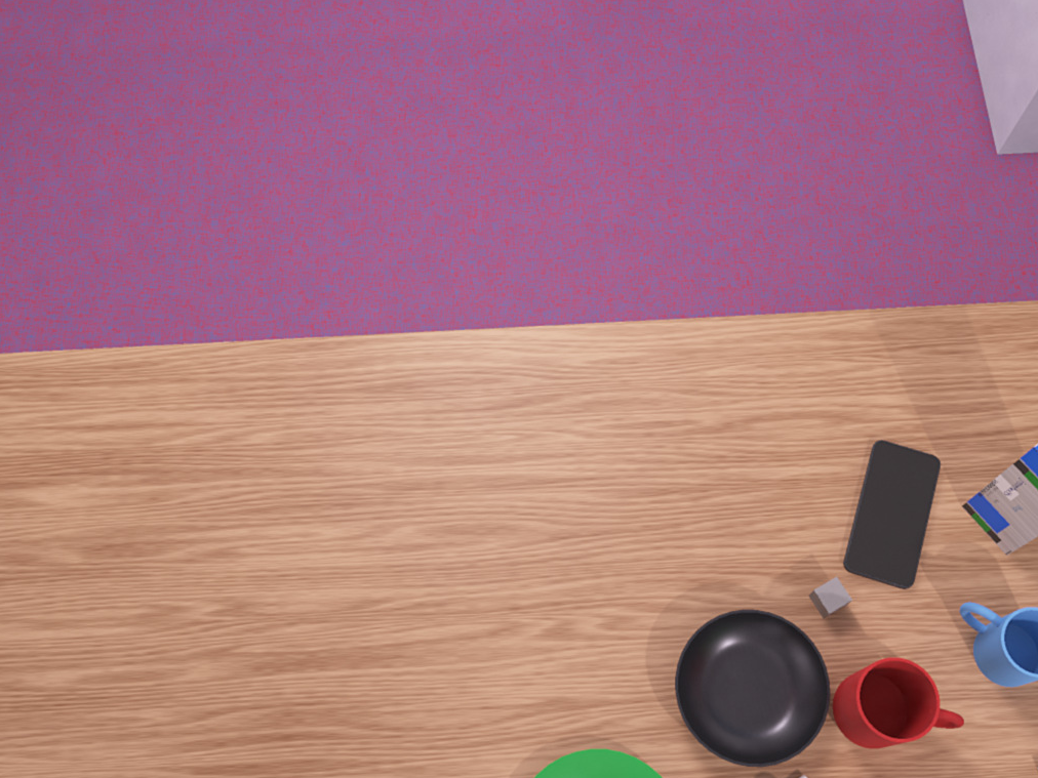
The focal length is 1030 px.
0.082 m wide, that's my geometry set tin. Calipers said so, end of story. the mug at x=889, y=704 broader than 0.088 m yep
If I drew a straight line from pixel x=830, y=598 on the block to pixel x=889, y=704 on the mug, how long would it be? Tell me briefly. Pixel x=830, y=598 on the block and pixel x=889, y=704 on the mug are 0.126 m apart.
